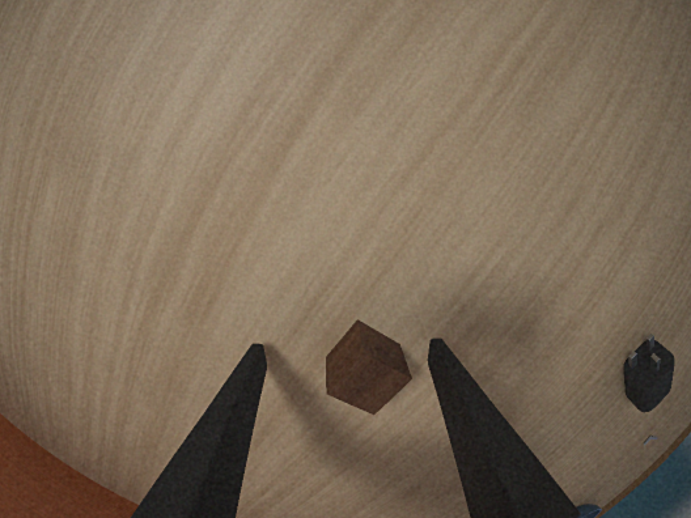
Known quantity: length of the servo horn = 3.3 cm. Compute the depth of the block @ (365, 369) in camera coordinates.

~12.9 cm

